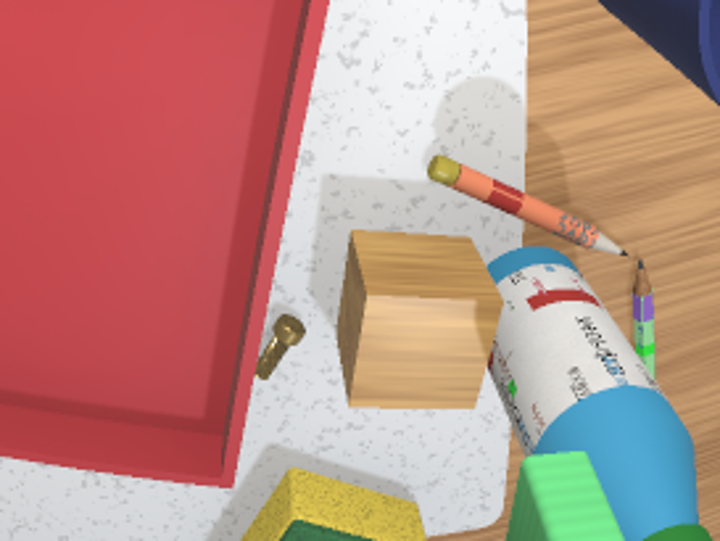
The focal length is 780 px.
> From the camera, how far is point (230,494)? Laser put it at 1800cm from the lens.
I think there's been a mix-up: it looks like 36cm, not 1800cm.
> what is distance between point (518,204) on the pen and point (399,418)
~11.6cm
